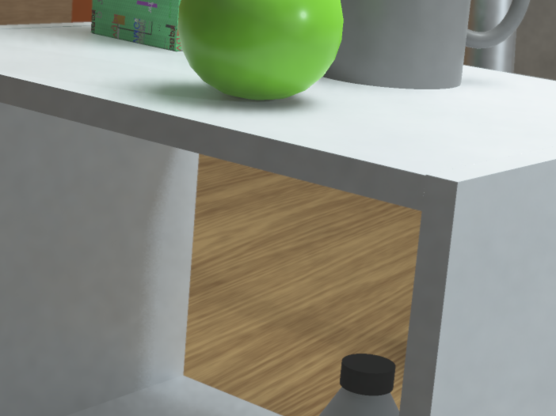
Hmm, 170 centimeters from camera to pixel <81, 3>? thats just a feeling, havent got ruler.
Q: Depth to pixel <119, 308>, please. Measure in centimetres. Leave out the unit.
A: 97.2
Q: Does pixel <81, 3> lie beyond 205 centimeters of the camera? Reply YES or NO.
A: YES.
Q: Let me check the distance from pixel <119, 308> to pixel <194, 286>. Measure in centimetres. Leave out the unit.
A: 35.6
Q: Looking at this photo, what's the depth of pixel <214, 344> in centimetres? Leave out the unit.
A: 116.6
